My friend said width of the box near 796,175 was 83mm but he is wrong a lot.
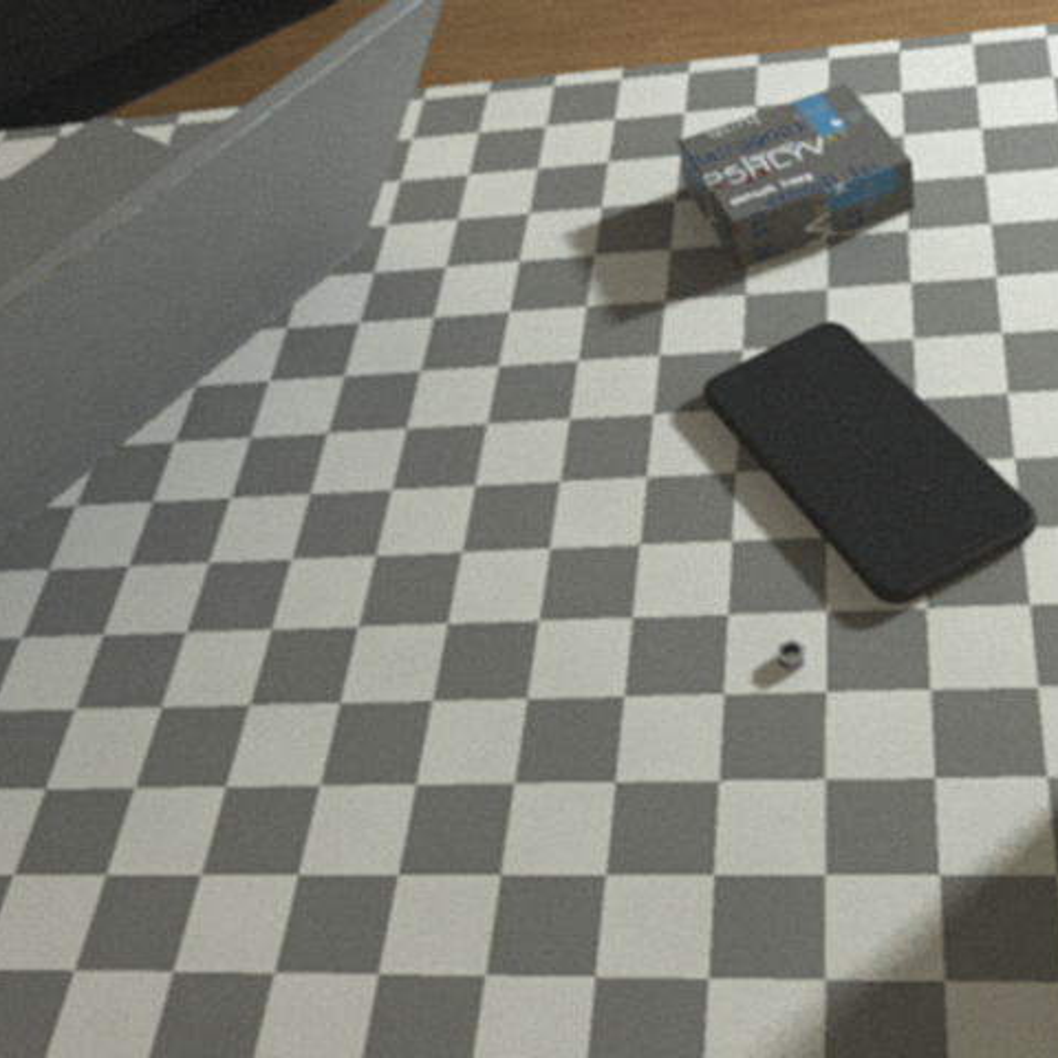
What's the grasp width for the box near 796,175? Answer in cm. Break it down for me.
Distance ~ 74.7 cm
Edges: (698, 208), (894, 141)
Apparent size = sqrt((894 - 698)**2 + (208 - 141)**2) = 207 px
Focal length ~ 1600 px
Real size = distance * apparent size / focal length = 74.7 * 207 / 1600 = 9.7 cm
